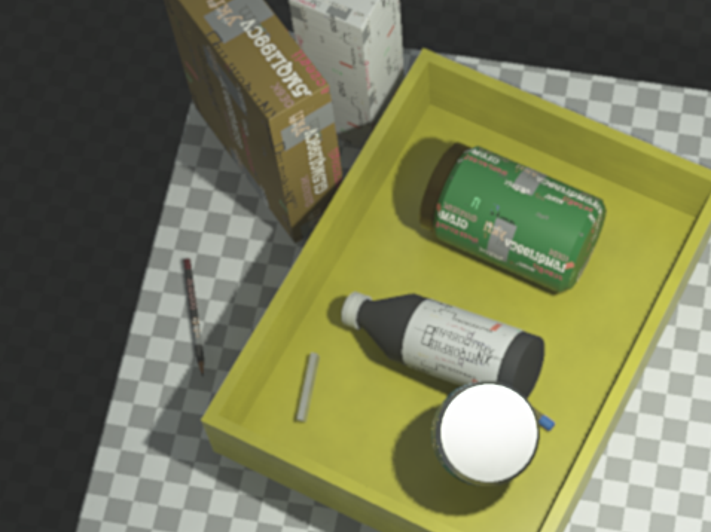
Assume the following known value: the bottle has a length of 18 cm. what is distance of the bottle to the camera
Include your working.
Physical size ≈ 18.0 cm (from the question)
Edge pixels: (343, 307), (539, 374)
Size in the image = sqrt((539 - 343)^2 + (374 - 307)^2) = 207 px
Focal length ≈ 1680 px
Distance from the camera = focal length * physical size / size in the image = 1680 * 18.0 / 207 = 146.1 cm
